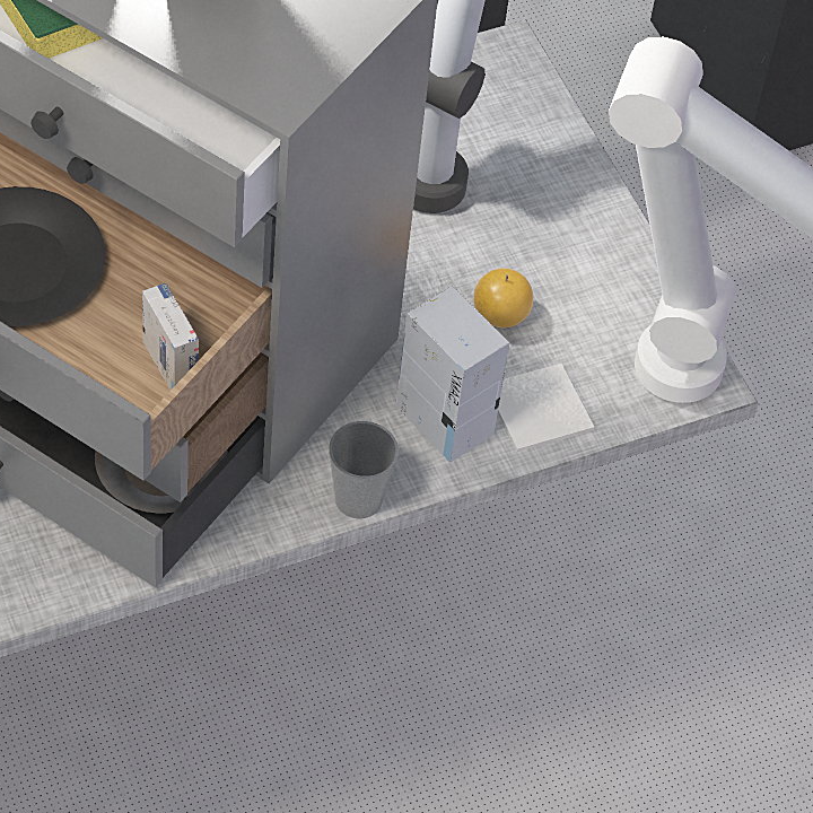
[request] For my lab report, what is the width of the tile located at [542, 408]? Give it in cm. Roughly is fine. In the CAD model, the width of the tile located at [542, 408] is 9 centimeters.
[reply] 9 centimeters wide.
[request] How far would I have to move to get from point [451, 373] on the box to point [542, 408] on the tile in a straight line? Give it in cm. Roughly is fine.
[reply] Straight line: 19 centimeters.
